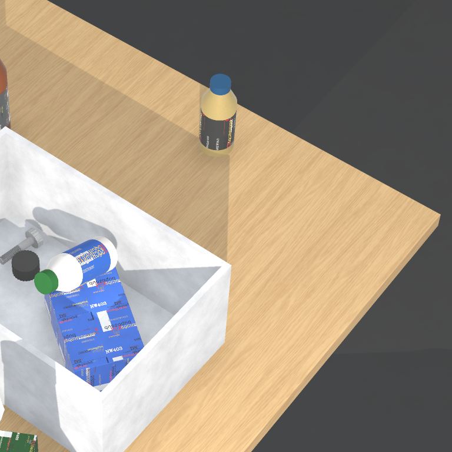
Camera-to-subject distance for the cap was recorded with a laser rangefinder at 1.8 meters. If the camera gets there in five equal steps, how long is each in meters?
0.36

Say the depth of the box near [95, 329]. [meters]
1.7

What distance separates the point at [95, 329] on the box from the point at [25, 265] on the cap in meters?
0.14

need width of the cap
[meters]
0.03

